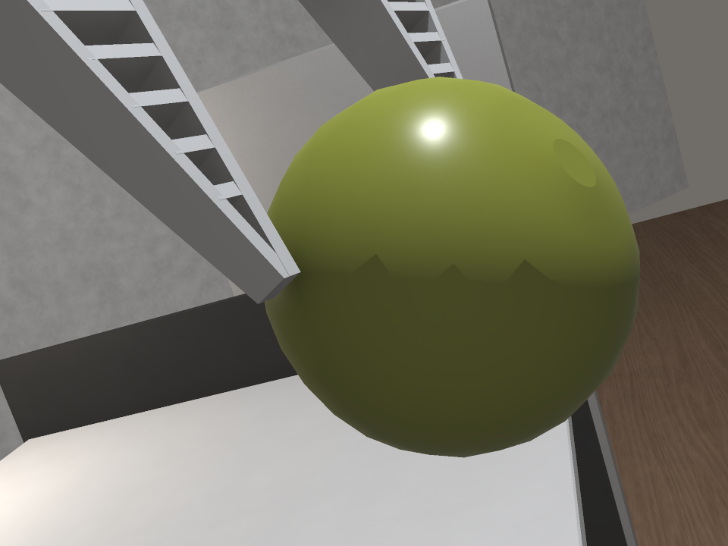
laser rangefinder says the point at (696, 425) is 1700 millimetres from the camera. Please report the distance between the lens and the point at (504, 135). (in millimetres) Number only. 128
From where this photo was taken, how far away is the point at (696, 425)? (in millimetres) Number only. 1700
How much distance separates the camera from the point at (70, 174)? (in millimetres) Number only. 2685
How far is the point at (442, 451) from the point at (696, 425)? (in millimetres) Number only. 1719
